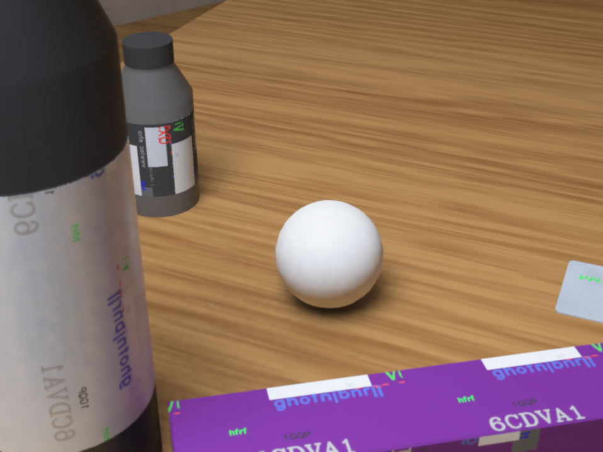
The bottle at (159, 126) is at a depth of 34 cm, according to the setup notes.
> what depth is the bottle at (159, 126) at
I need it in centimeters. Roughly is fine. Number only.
34
